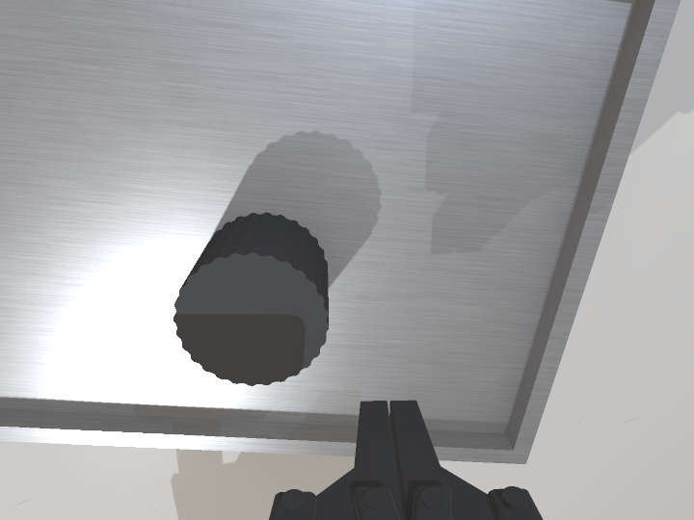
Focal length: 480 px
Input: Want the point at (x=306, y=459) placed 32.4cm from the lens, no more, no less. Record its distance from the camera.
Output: roughly 19cm
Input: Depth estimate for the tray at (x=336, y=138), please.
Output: roughly 13.8cm
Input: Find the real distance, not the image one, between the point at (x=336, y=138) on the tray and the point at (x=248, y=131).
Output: roughly 2.5cm
